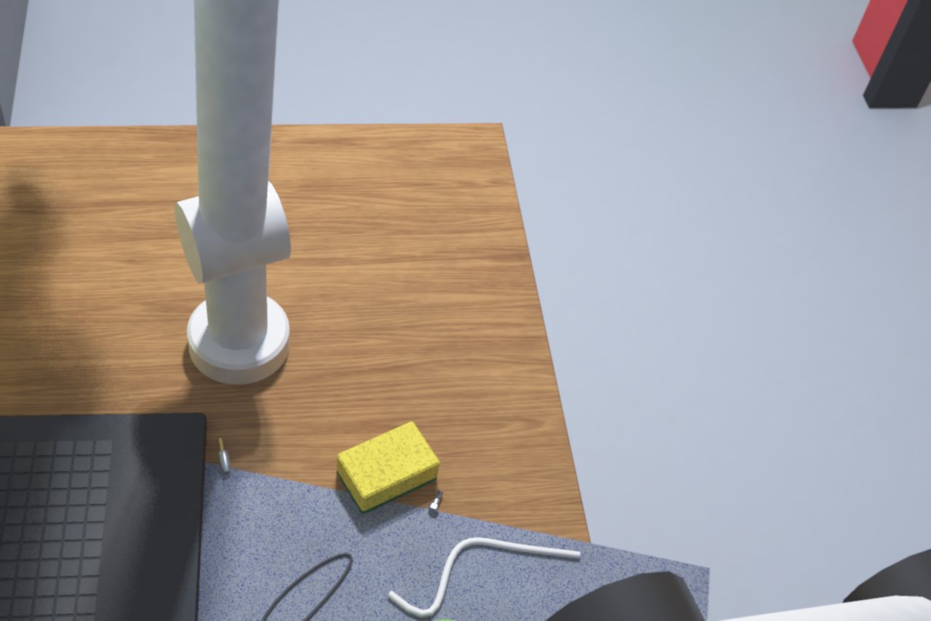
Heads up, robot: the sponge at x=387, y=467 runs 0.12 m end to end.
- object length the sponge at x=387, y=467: 0.12 m.
